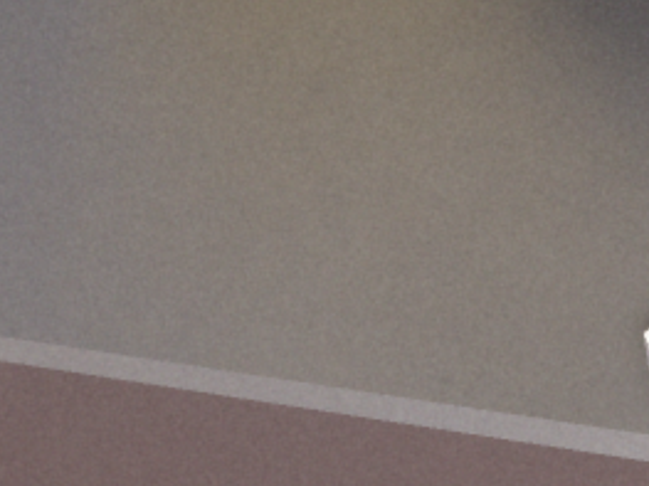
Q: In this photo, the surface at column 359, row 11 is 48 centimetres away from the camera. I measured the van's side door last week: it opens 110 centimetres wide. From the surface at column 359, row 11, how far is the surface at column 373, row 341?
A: 8.3 centimetres
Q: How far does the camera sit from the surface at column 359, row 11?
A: 48 centimetres
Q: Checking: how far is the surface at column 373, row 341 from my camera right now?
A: 41.7 centimetres
